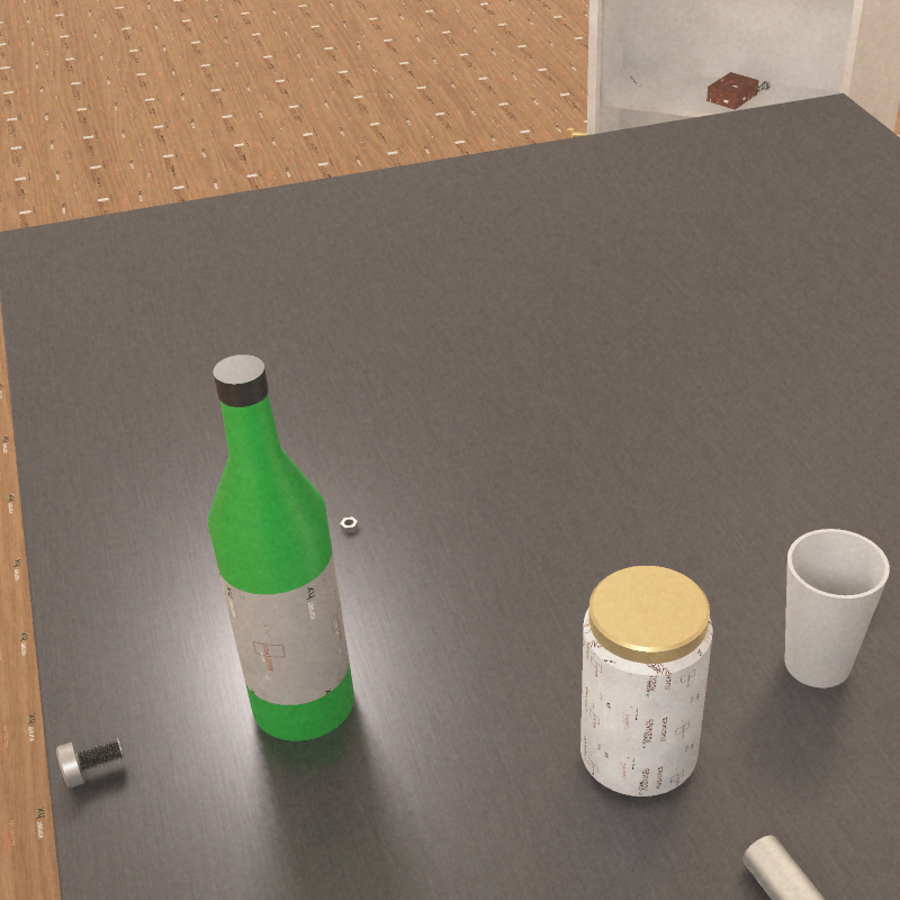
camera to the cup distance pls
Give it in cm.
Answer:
92.4
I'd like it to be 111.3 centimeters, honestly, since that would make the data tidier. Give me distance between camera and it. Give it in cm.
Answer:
92.4
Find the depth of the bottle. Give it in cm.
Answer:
83.2
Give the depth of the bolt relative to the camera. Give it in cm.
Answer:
90.8
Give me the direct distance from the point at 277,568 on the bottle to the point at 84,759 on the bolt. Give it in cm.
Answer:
21.7
